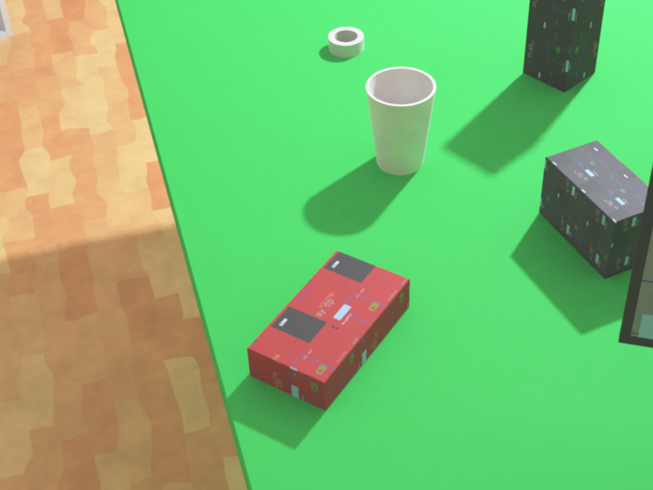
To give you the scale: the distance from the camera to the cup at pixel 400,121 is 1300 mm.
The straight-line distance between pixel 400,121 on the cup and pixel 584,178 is 219 mm.
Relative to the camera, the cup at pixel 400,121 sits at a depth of 1300 mm.
